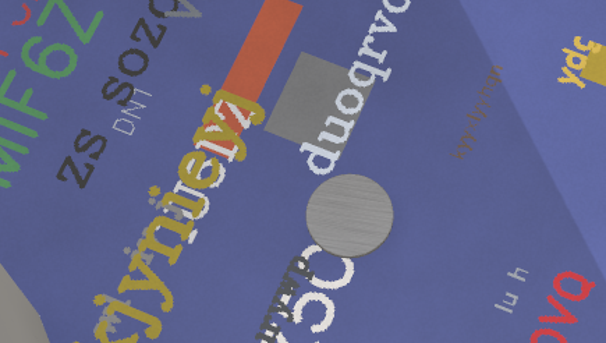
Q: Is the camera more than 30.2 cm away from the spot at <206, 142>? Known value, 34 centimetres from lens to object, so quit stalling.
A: yes
